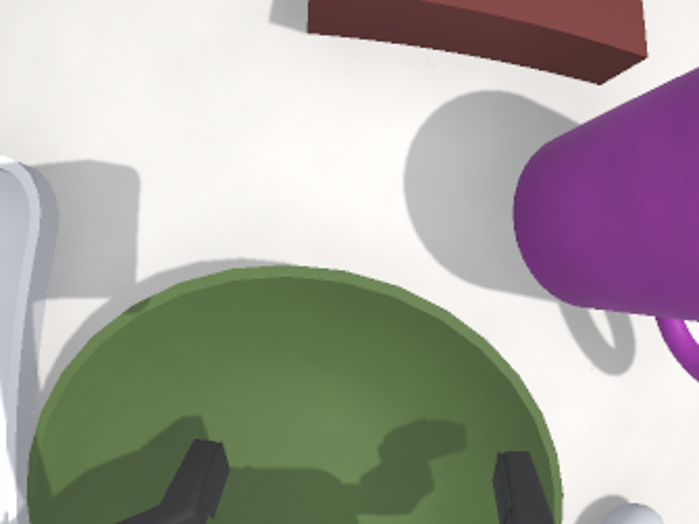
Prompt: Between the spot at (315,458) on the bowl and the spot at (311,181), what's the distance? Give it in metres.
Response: 0.092

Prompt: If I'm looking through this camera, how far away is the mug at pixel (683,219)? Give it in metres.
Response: 0.087

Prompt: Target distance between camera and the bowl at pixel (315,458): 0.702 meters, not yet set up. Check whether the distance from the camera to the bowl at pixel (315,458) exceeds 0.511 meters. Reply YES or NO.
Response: NO

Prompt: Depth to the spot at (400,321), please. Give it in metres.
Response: 0.139

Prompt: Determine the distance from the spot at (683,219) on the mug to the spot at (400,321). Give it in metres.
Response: 0.079

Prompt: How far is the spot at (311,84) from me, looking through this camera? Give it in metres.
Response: 0.168

